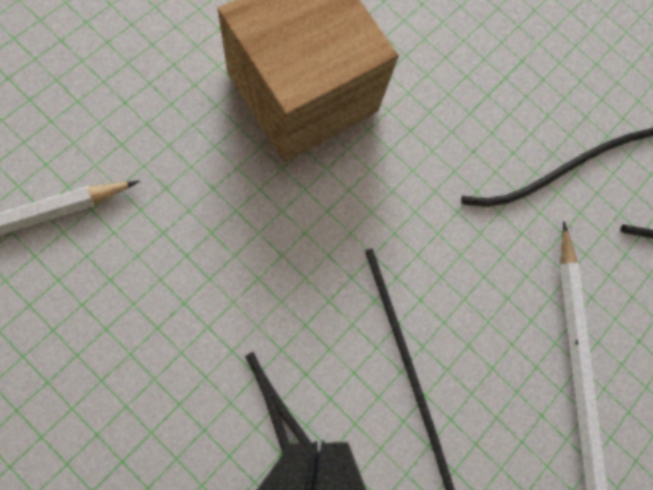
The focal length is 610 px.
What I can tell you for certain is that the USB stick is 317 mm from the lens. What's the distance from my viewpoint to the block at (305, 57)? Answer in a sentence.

The range from the camera to the block at (305, 57) is 205 mm.

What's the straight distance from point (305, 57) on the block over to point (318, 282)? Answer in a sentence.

Measured in 3D, the distance from point (305, 57) on the block to point (318, 282) is 84 mm.

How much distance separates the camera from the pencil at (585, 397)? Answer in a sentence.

Along the camera's viewing axis, the pencil at (585, 397) is 225 mm out.

